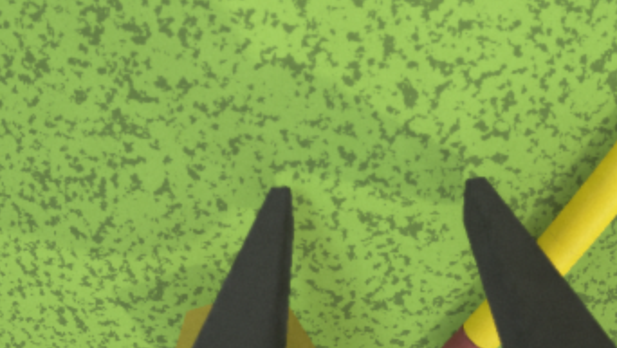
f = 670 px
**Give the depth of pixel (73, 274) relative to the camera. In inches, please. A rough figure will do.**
8

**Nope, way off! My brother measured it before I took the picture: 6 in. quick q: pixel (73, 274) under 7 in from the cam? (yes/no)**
Yes.

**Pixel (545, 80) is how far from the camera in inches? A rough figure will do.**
5

